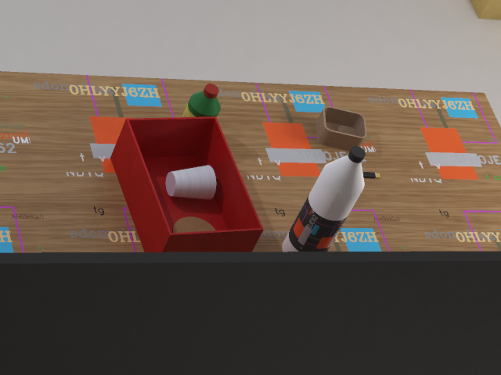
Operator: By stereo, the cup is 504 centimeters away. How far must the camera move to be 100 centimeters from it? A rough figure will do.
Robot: That would be 404 centimeters.
